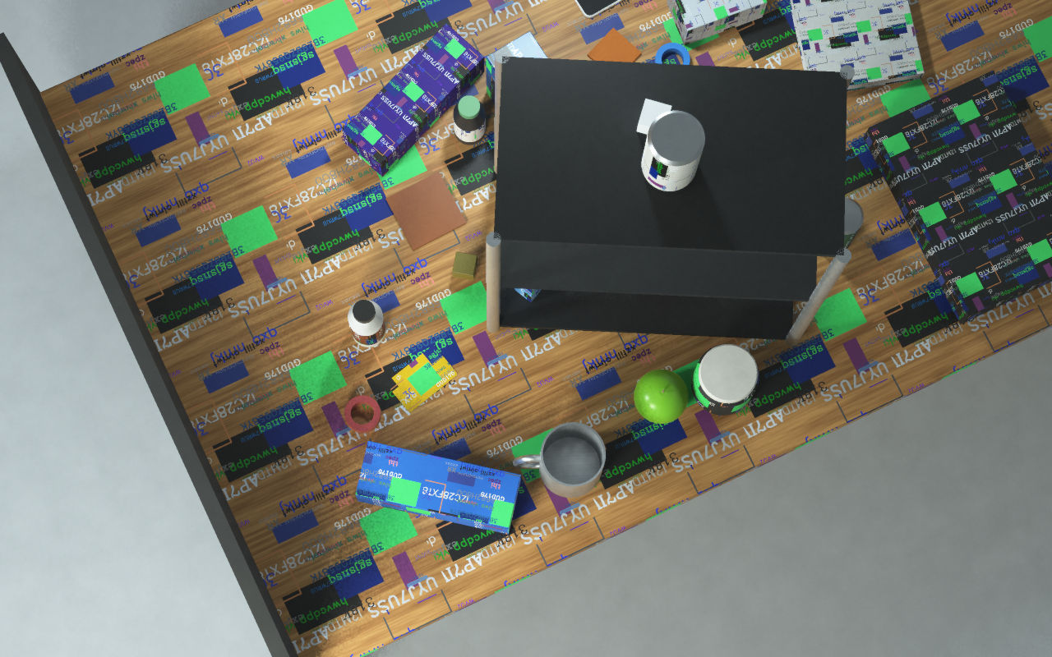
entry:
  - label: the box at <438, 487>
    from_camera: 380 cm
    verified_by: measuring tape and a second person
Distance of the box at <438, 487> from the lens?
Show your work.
Distance from the camera = 380.0 cm (as stated)
No estimate is needed, so the answer is 380.0 cm.
